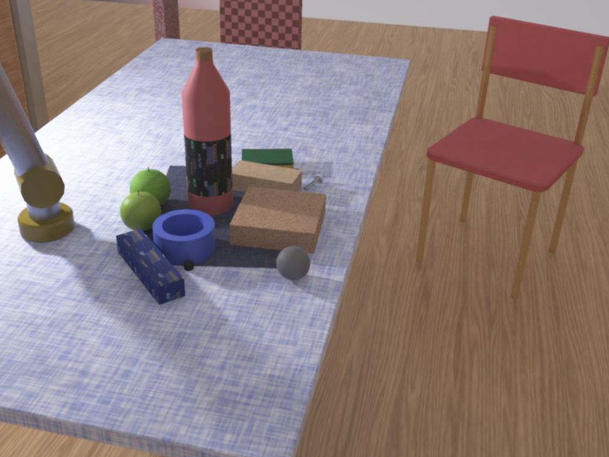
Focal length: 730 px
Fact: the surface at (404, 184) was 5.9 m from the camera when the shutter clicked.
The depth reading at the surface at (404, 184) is 5.9 m.
